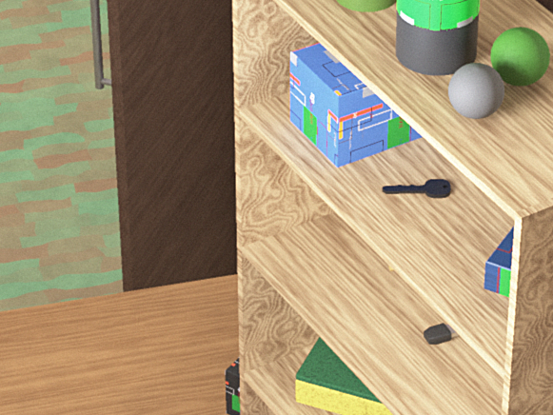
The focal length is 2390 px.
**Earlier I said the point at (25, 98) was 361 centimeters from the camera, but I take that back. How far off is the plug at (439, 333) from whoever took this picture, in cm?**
194 centimeters

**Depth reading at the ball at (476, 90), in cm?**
167 centimeters

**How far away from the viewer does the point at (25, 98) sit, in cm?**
407 centimeters

